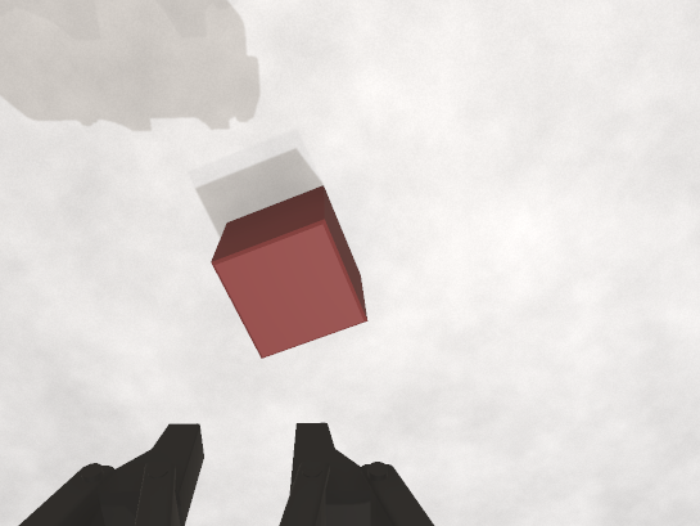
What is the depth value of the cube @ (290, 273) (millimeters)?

255 mm

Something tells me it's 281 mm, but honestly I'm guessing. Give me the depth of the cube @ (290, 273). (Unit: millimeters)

255 mm

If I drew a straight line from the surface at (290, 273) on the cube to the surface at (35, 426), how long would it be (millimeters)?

198 mm

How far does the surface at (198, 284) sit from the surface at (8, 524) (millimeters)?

209 mm

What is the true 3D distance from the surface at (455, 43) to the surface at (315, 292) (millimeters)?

126 mm

